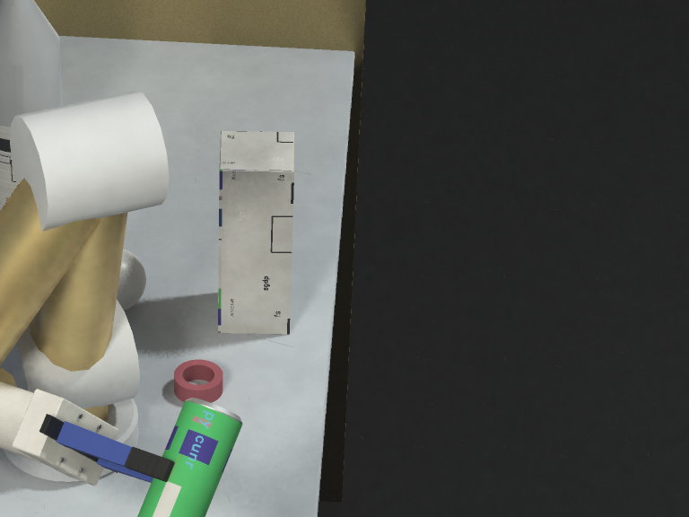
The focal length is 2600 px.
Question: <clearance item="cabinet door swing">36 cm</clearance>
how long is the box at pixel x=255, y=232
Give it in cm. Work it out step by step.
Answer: Distance from the camera ≈ 265.8 cm
Opposite edges: (255, 333), (257, 131)
Size in pixels = √((257 - 255)² + (333 - 131)²) = 202 px
Real size = distance from the camera × size in pixels / focal length = 265.8 × 202 / 2600 = 20.7 cm
